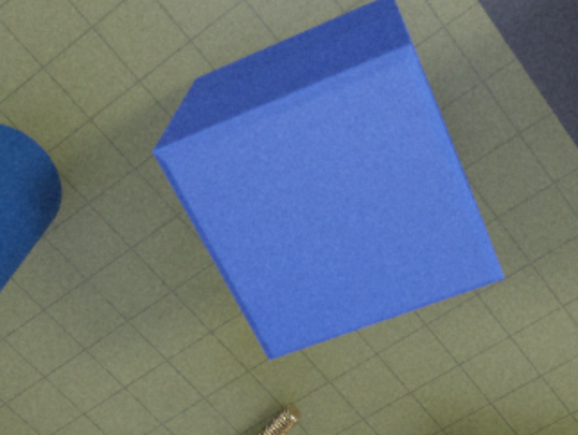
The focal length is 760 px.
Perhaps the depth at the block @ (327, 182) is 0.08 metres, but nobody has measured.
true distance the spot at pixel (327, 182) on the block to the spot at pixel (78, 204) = 0.06 metres.
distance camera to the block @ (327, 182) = 0.1 metres.
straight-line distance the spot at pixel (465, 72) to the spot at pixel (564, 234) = 0.04 metres.
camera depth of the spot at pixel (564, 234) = 0.14 metres.
